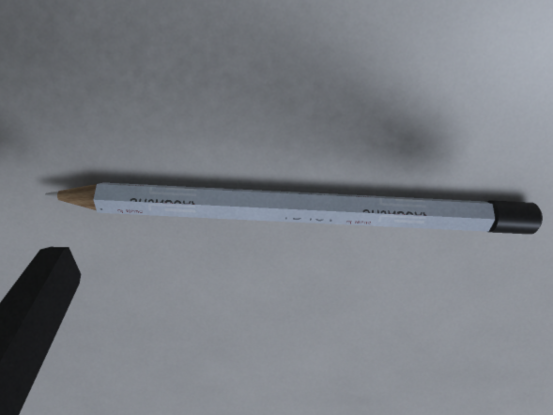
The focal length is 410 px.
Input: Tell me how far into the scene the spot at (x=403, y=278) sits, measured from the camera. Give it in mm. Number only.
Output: 143
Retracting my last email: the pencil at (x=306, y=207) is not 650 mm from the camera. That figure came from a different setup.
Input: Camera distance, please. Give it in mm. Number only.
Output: 113
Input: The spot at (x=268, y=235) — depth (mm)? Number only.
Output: 131
